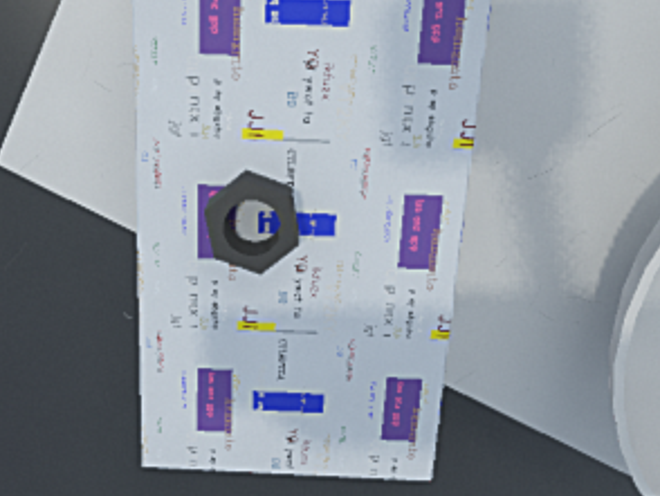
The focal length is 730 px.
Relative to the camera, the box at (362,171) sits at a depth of 9 inches.
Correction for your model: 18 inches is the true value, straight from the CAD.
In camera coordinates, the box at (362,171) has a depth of 18 inches.
